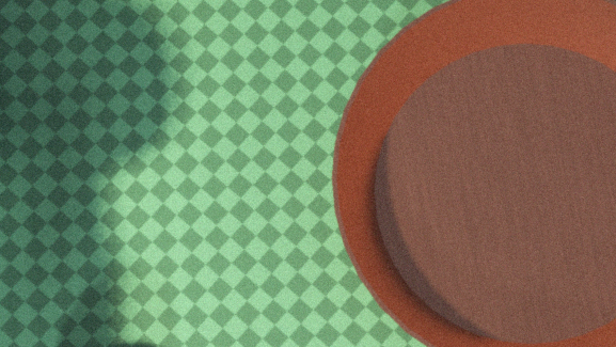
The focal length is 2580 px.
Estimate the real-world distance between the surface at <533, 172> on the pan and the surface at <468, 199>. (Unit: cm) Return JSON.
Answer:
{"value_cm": 4}
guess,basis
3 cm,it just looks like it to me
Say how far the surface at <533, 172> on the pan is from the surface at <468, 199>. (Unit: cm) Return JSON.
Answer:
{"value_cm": 4}
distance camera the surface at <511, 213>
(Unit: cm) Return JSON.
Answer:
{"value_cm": 157}
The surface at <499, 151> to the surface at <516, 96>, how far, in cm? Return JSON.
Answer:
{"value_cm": 4}
